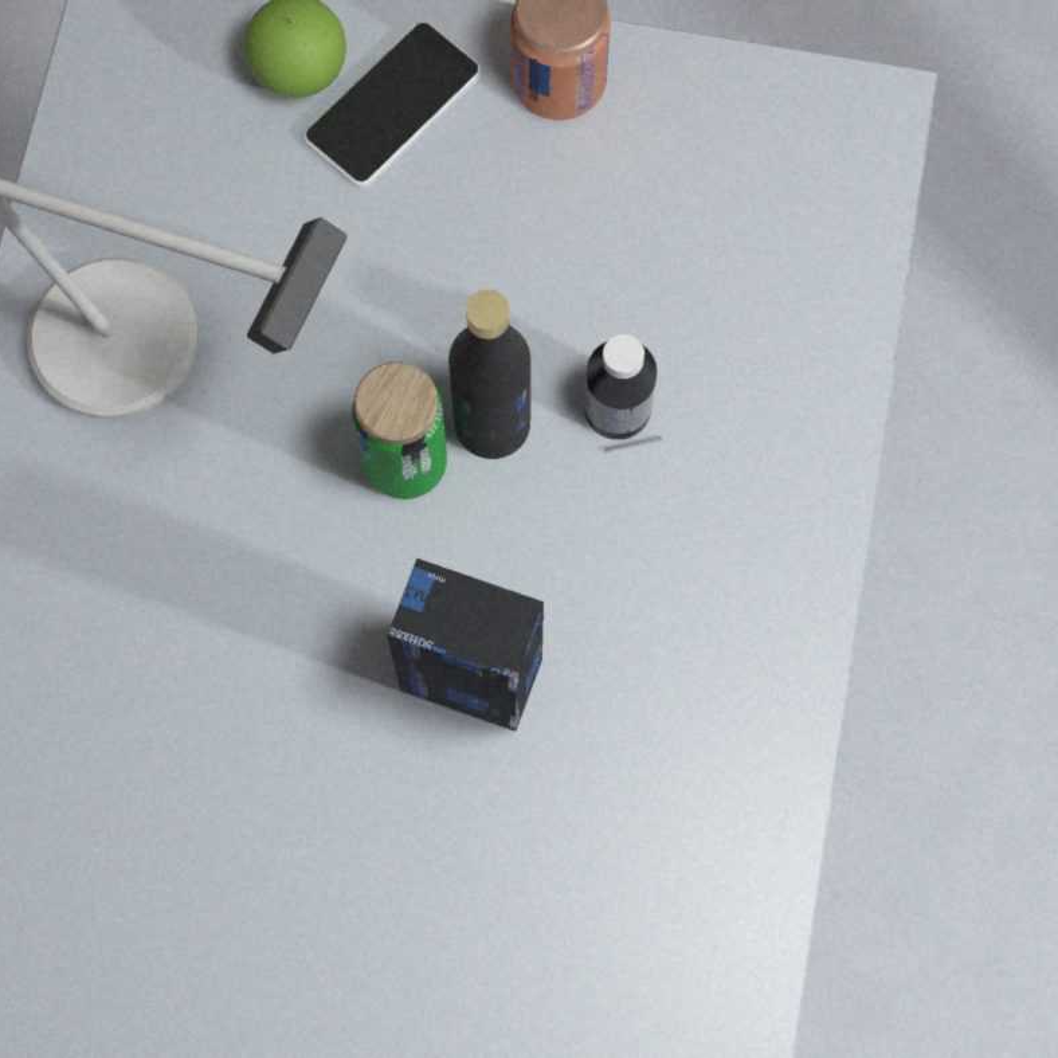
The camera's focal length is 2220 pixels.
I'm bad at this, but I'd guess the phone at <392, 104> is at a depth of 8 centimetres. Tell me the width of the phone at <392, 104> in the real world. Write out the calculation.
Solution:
Depth ≈ 182.0 cm
Endpoints: (364, 74), (421, 133)
Span in pixels = √((421 - 364)² + (133 - 74)²) = 82 px
Real span = depth × span in pixels / focal length = 182.0 × 82 / 2220 = 6.7 cm
